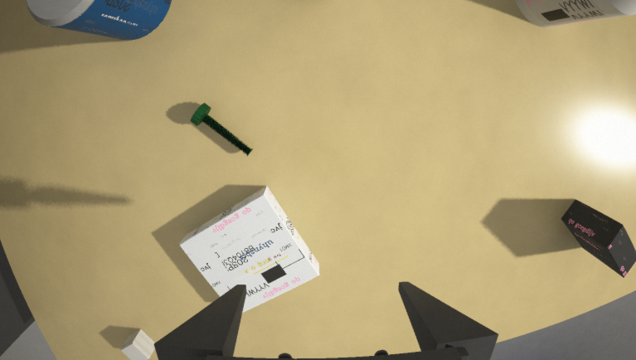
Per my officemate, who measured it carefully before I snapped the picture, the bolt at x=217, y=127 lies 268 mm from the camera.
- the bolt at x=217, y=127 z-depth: 268 mm.
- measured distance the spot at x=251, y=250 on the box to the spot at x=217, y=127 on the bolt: 107 mm.
